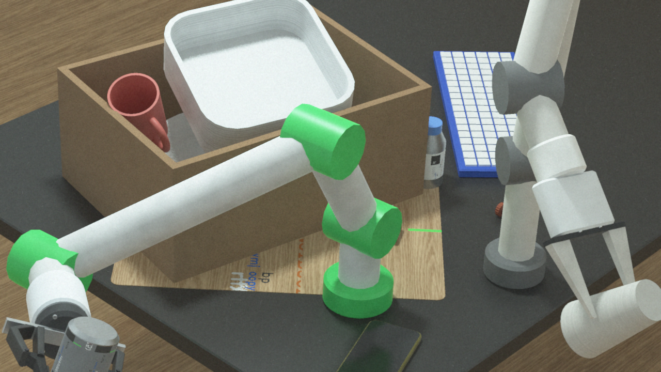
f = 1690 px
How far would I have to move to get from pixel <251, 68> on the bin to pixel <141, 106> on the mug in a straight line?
About 0.16 metres

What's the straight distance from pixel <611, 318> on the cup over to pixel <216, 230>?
About 0.56 metres

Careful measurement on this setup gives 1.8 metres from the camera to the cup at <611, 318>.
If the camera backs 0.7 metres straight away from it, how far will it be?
2.5 metres

